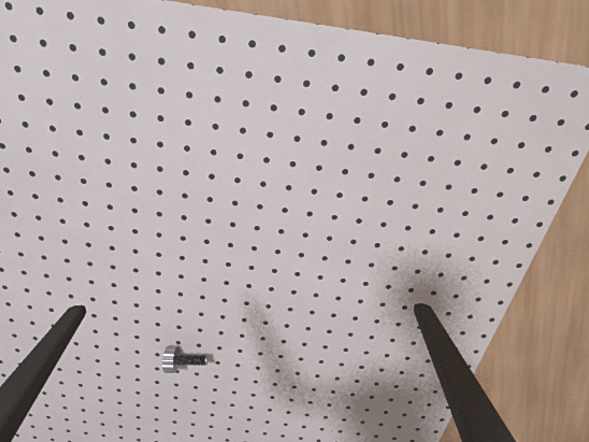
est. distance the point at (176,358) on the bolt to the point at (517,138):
27 cm
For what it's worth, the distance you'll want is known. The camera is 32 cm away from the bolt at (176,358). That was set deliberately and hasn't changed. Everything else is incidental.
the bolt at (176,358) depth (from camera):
32 cm
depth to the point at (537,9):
21.5 cm
